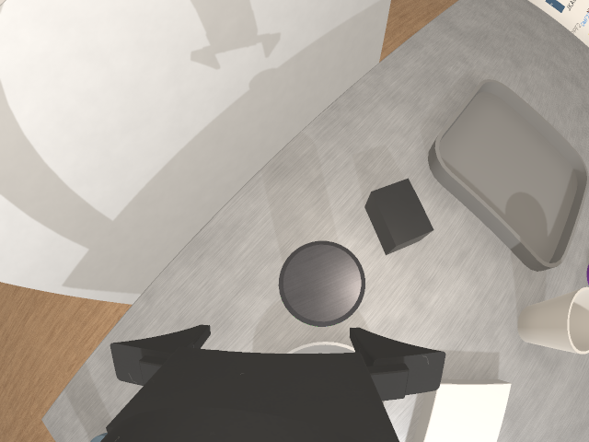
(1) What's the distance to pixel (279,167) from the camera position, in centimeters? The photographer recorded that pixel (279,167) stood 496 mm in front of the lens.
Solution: 49.6
